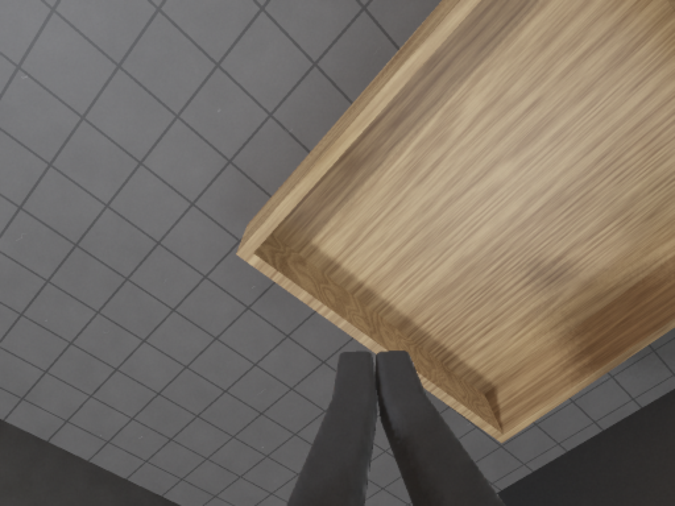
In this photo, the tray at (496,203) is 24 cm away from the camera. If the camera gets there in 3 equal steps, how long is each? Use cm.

8

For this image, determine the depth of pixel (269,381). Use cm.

30

